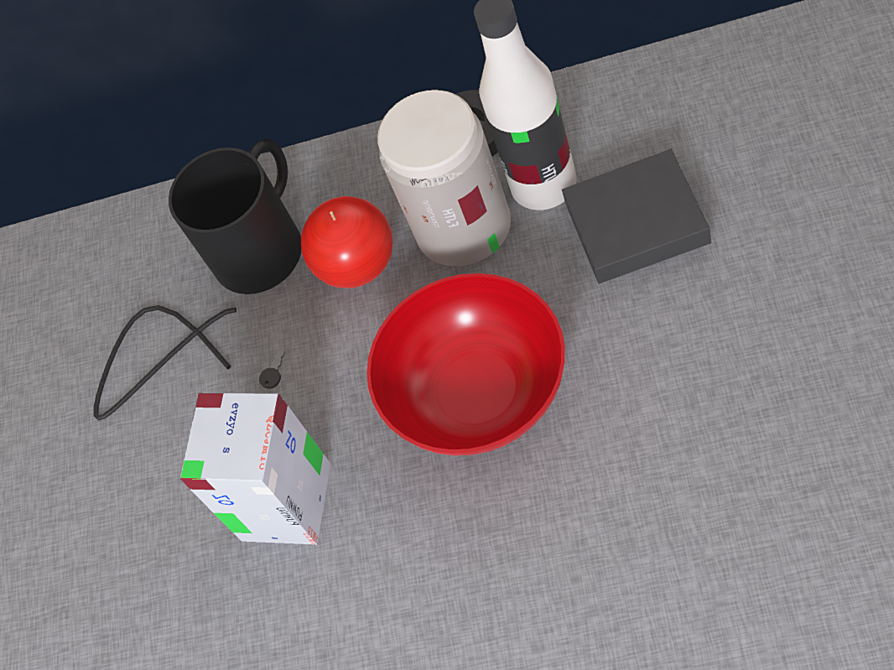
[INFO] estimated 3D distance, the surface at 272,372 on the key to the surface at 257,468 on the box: 8.1 inches
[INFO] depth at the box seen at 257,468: 39.9 inches
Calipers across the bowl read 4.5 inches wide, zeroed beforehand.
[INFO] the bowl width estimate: 4.5 inches
